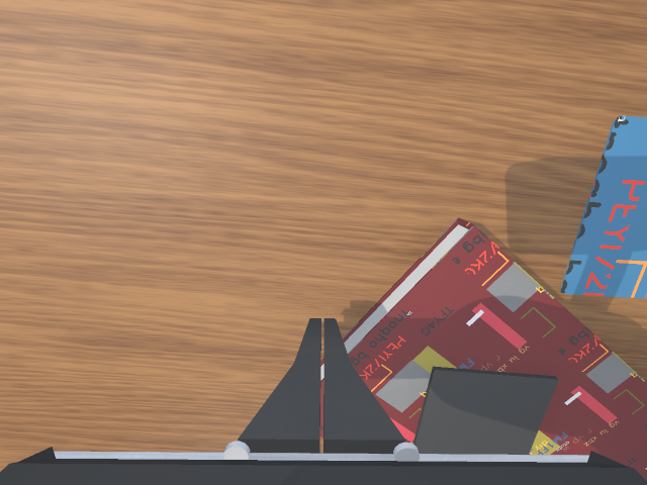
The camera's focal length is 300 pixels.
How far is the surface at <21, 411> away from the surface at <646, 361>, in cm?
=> 35.8
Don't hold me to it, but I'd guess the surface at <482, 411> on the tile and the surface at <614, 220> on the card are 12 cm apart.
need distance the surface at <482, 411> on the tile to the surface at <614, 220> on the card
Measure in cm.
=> 11.4
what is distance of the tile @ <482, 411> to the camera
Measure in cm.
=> 15.3
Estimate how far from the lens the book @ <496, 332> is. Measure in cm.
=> 14.3
